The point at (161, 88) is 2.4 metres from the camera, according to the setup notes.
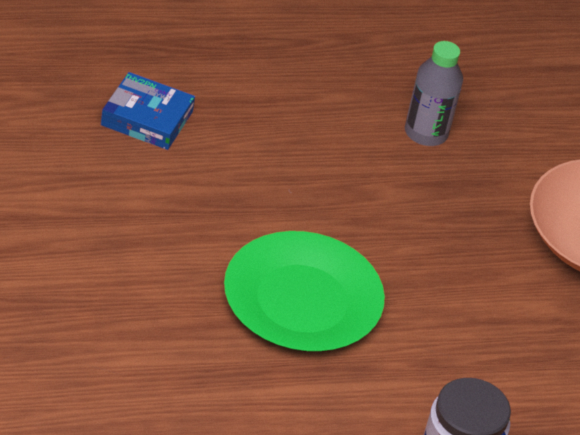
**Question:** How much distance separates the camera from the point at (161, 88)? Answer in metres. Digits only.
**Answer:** 2.4

